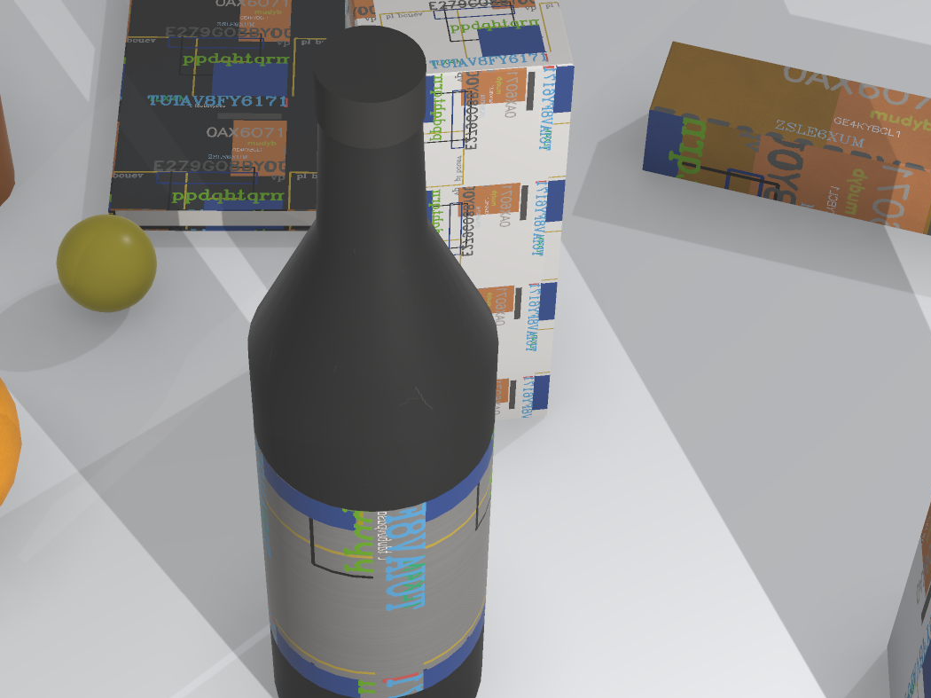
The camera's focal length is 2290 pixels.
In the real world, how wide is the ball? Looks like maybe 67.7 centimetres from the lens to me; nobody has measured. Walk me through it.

Distance ≈ 91.5 cm
Edge pixels: (56, 263), (156, 263)
Size in the image = 156 - 56 = 100 px
Real size = distance × size in the image / focal length = 91.5 × 100 / 2290 = 4.0 cm
